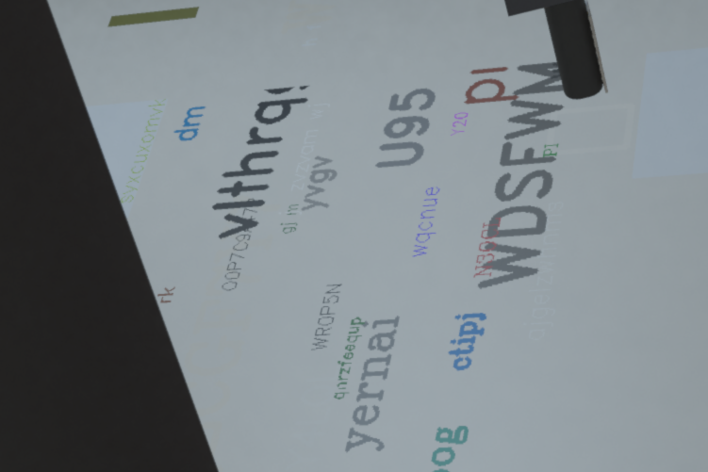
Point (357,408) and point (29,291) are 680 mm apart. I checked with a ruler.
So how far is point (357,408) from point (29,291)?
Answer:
680 mm
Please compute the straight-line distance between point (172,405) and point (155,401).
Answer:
6 mm
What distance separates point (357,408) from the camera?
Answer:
902 mm
